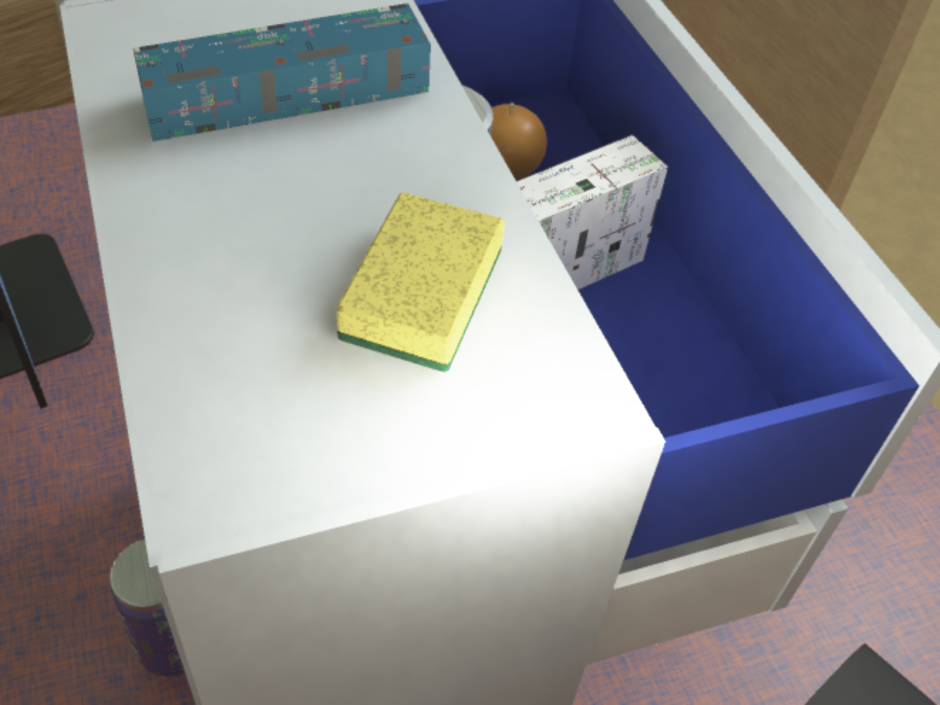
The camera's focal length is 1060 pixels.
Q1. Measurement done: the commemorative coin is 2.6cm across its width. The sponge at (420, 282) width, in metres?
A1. 0.062 m

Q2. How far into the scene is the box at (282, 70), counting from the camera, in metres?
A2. 0.633 m

